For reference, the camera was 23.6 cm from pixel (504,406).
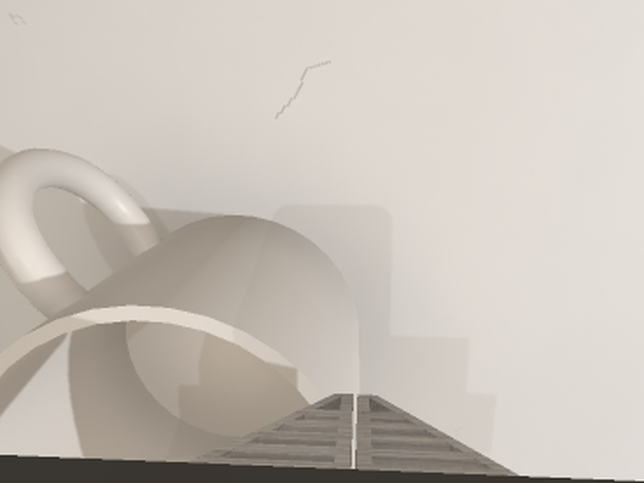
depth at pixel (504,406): 23.6 cm
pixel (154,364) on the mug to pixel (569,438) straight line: 16.5 cm
